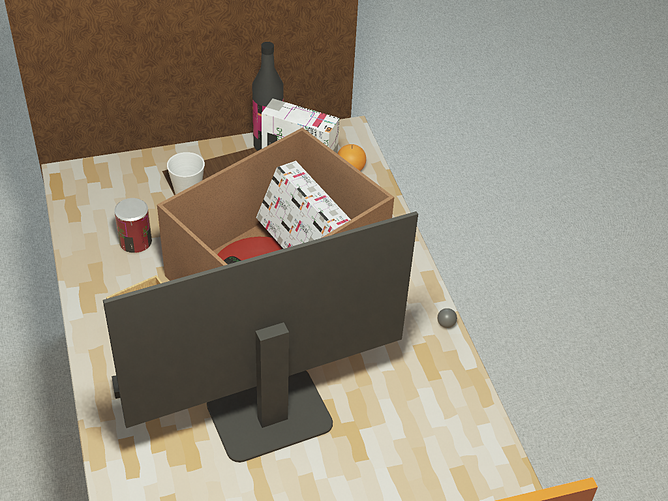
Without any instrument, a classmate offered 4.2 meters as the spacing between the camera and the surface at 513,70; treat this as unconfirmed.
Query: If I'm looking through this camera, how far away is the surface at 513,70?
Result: approx. 4.32 meters
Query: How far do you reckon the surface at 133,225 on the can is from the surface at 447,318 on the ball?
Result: approx. 0.72 meters
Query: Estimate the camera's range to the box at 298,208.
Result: approx. 2.29 meters
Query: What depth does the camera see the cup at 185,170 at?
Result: approx. 2.55 meters
